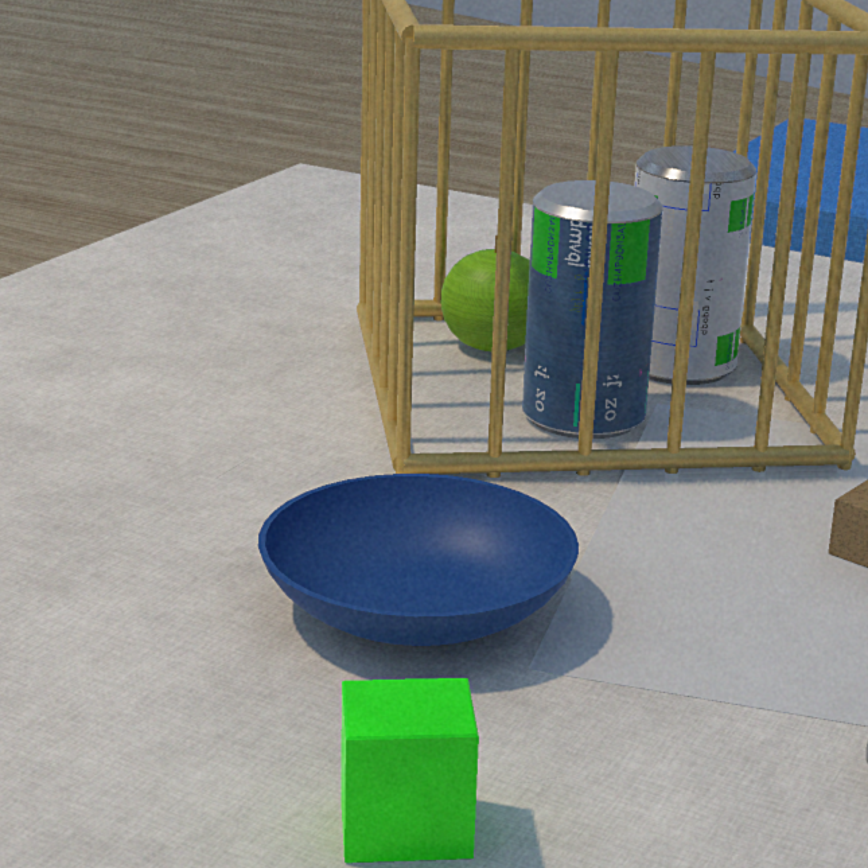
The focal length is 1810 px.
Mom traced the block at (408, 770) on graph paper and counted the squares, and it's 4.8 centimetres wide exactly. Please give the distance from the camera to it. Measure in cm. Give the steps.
Real size = 4.8 cm (given)
Endpoints: (341, 770), (477, 770)
Size in the image = 477 − 341 = 136 px
Distance from the camera = focal length × real size ÷ size in the image = 1810 × 4.8 ÷ 136 = 63.9 cm
